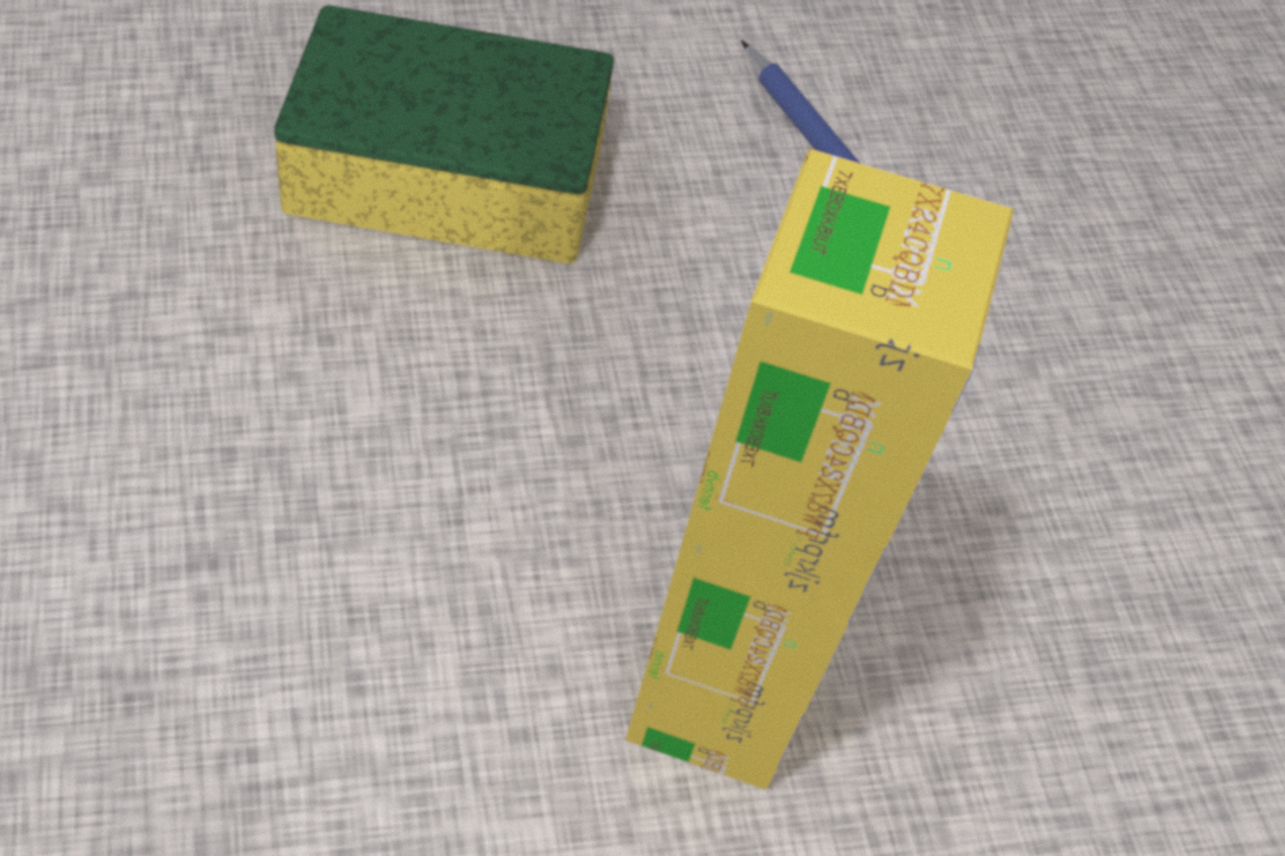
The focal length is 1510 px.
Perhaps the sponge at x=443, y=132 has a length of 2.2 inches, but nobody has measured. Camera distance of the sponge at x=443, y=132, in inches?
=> 20.9 inches.
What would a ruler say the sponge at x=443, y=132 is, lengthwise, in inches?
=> 4.5 inches.
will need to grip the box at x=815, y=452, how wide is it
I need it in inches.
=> 1.7 inches.
